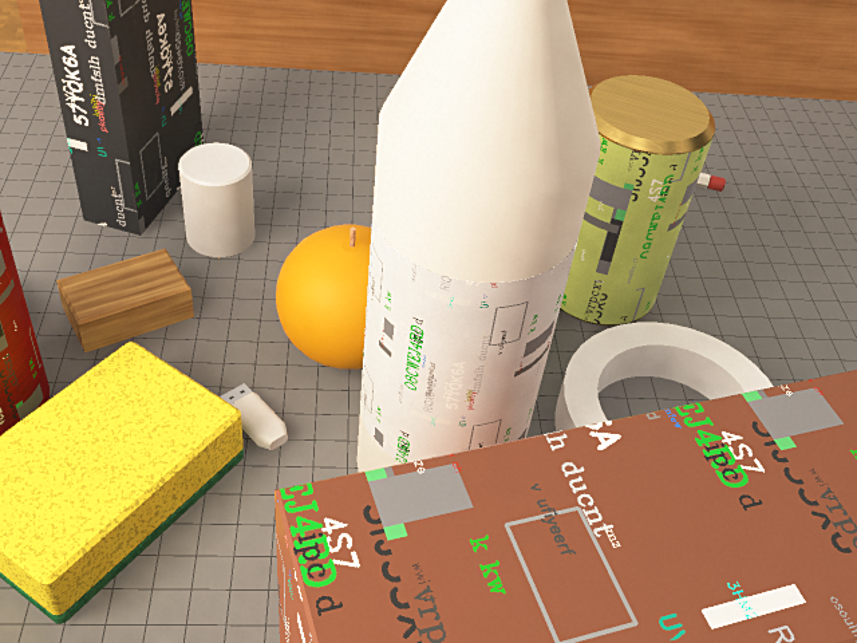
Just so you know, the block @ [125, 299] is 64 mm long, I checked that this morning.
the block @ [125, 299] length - 64 mm
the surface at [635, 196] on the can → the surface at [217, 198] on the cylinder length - 238 mm
